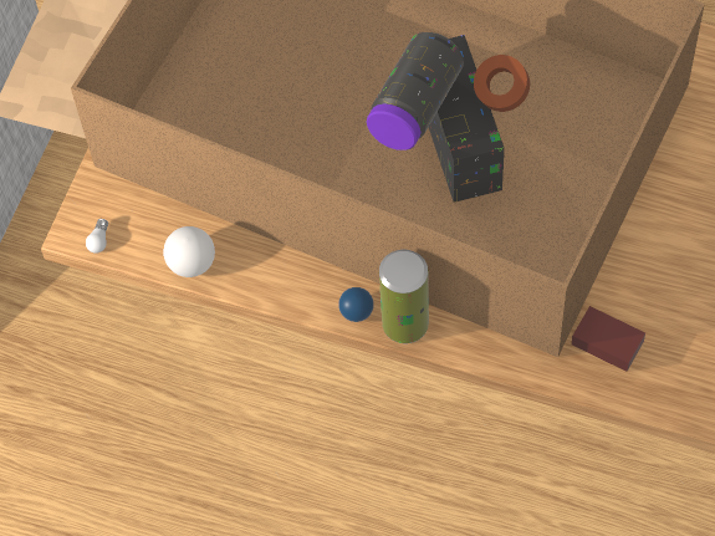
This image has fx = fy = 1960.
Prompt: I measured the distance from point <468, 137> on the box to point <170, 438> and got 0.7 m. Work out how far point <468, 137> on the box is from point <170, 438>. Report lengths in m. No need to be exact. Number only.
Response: 0.7

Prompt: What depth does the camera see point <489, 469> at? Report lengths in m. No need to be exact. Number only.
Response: 2.3

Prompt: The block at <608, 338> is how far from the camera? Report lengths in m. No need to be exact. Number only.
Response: 1.8

